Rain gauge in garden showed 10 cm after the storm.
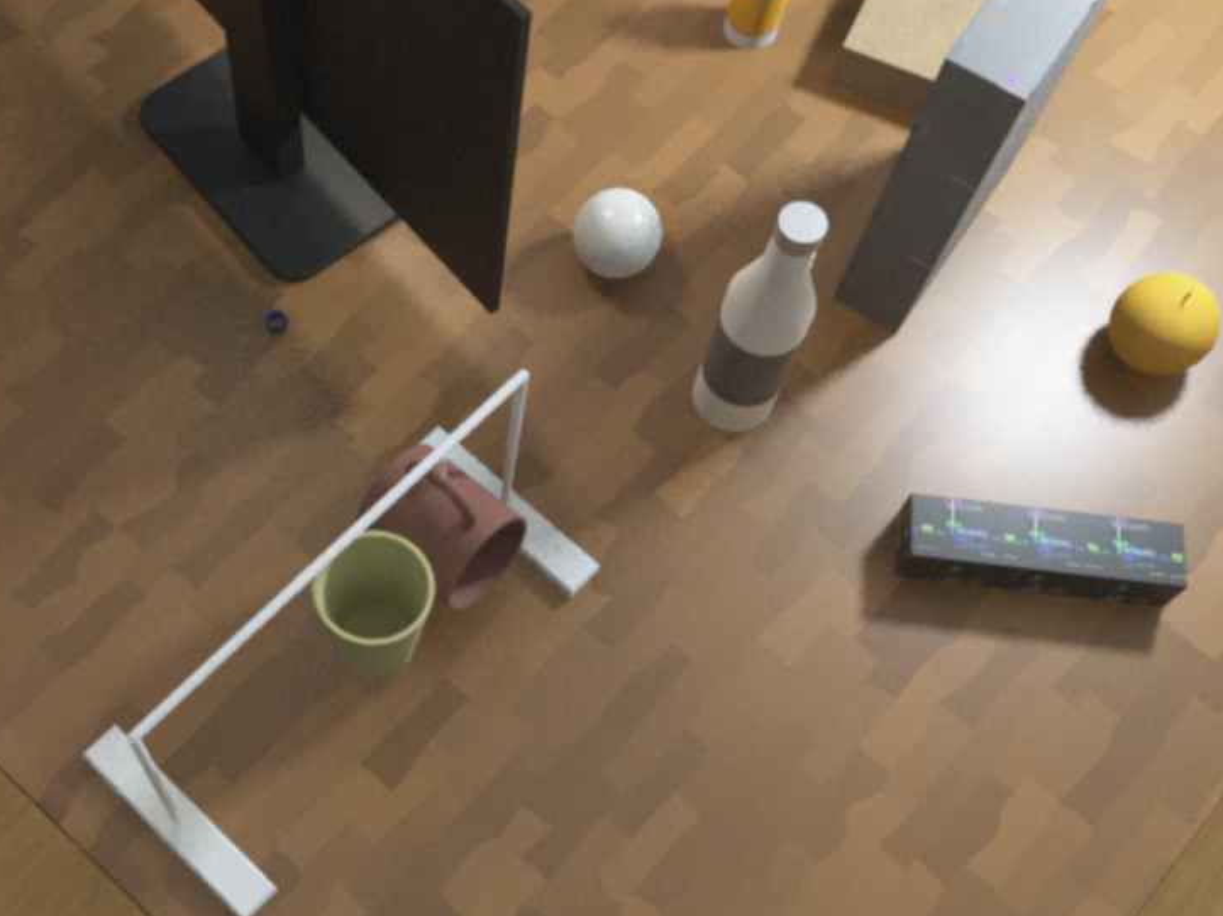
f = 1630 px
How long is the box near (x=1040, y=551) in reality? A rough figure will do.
around 19 cm
